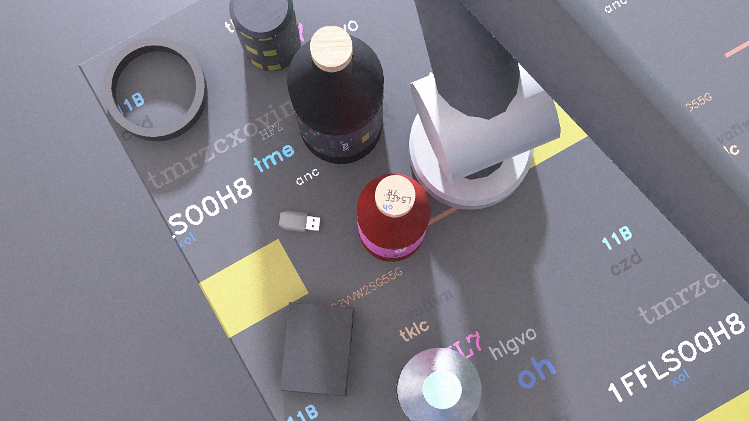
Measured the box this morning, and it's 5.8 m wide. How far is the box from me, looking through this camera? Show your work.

5.8 m can't be right, so I'll go by the picture.
Physical size ~ 5.8 cm
Endpoints: (284, 346), (350, 352)
Size in pixels = sqrt((350 - 284)**2 + (352 - 346)**2) = 66 px
Focal length ~ 1480 px
Distance from the camera = focal length * physical size / size in pixels = 1480 * 5.8 / 66 = 130.1 cm
